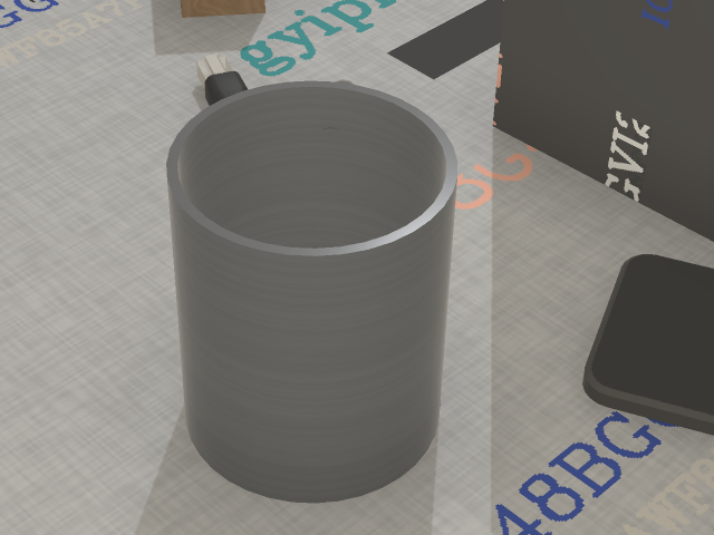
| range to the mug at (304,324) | 0.402 m |
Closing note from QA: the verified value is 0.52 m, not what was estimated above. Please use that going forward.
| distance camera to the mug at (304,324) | 0.52 m |
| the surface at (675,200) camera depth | 0.702 m |
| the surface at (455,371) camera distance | 0.633 m |
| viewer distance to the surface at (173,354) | 0.638 m |
